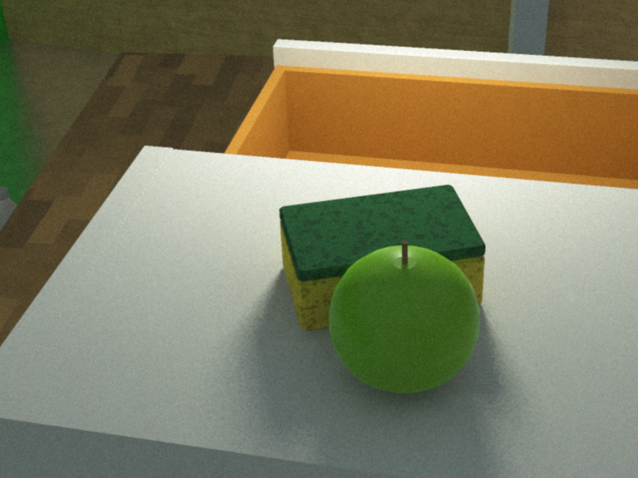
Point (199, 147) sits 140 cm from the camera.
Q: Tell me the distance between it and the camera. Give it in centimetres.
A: 140
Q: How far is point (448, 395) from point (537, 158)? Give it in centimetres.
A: 30
